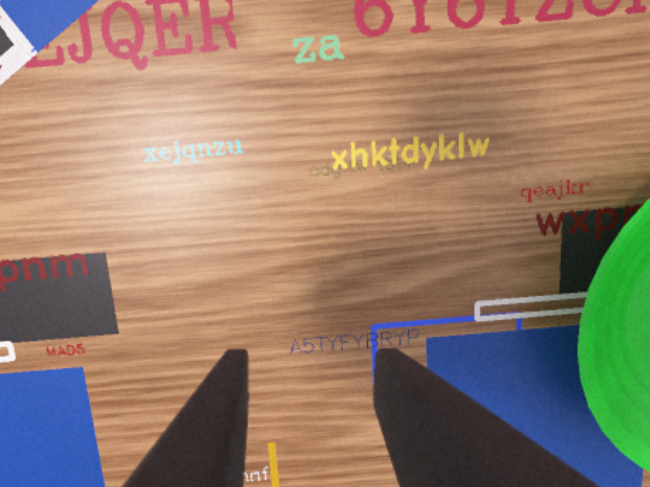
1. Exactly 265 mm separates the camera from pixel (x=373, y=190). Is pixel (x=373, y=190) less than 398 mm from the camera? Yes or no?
yes
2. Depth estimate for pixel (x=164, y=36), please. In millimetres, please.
240 mm
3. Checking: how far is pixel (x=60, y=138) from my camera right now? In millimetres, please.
243 mm
